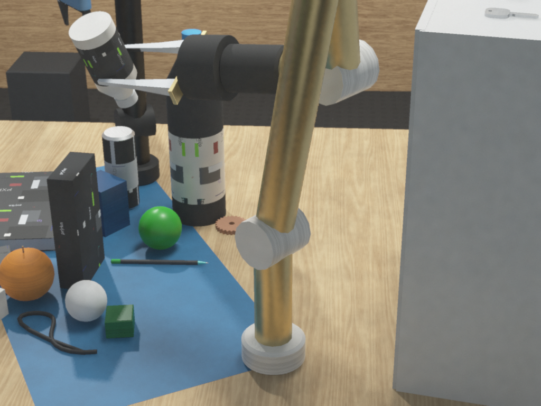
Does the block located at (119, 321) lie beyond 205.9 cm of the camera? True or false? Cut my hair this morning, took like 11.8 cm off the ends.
False

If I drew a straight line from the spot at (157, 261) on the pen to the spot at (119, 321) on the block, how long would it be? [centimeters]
Measured in 3D, the distance from the spot at (157, 261) on the pen to the spot at (119, 321) on the block is 19.2 cm.

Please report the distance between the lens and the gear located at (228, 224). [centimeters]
Seen from the camera, the gear located at (228, 224) lies at a depth of 160.3 cm.

